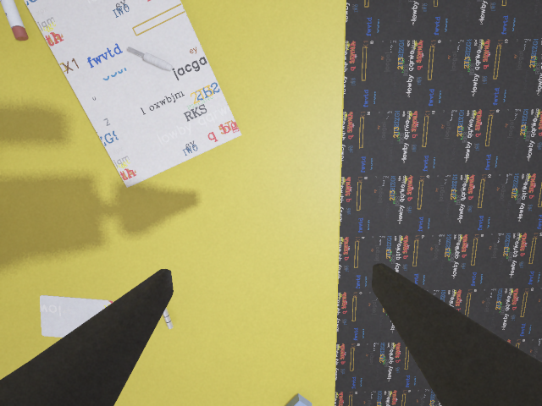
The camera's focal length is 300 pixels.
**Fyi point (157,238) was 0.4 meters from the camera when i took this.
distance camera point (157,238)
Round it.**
That's given as 0.4 meters.

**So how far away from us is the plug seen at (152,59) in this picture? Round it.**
That's 0.34 meters.

